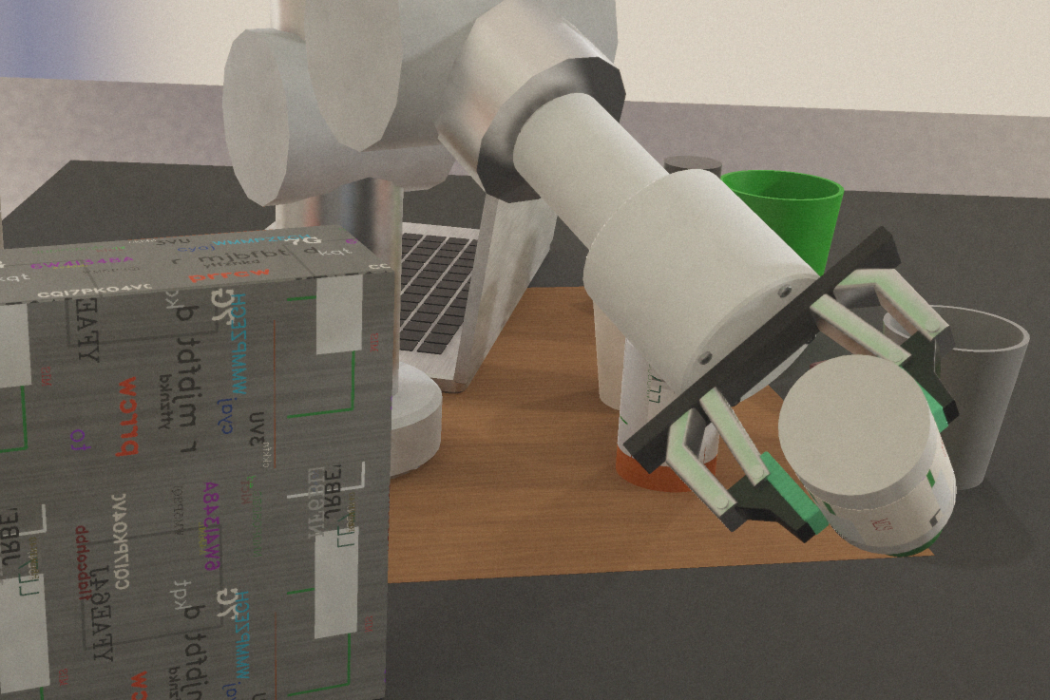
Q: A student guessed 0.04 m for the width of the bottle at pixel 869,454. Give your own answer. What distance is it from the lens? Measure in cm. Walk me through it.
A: Real span ≈ 4.2 cm
Edge pixels: (811, 497), (932, 416)
Apparent span = √((932 − 811)² + (497 − 416)²) = 146 px
Focal length ≈ 1520 px
Distance = focal length × real span / apparent span = 1520 × 4.2 / 146 = 43.7 cm
